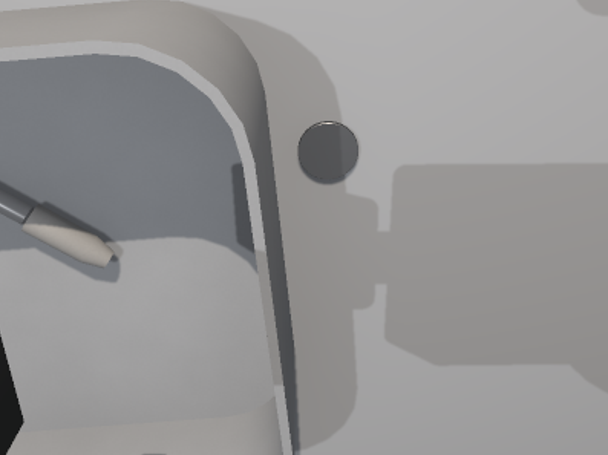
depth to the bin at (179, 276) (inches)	8.3
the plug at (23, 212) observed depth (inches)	7.5
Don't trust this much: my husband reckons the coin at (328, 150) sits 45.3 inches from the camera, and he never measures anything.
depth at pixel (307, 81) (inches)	7.2
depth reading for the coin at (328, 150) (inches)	7.5
